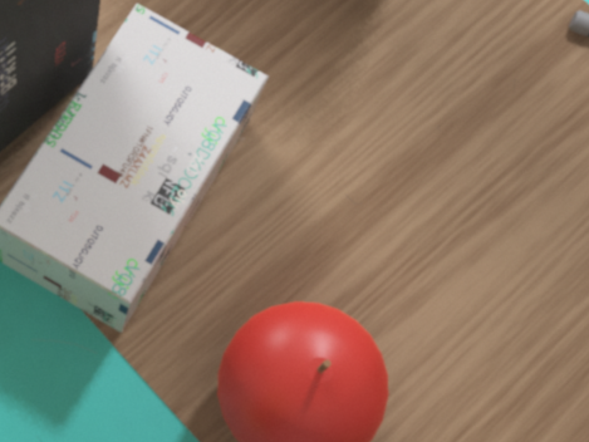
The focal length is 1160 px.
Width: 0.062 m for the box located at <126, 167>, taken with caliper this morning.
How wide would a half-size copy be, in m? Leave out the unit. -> 0.031
